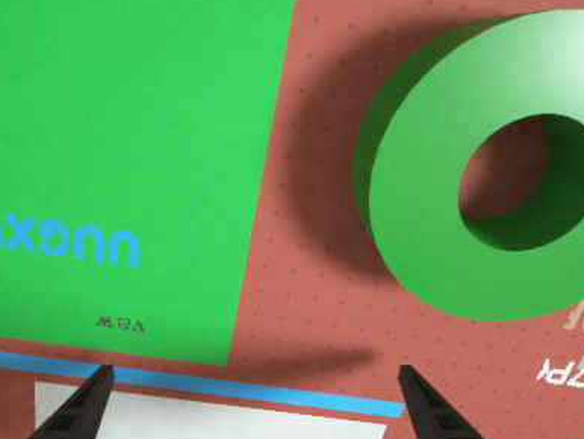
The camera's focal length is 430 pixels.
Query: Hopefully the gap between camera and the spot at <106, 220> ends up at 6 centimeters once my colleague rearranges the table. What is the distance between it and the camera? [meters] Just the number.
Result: 0.114
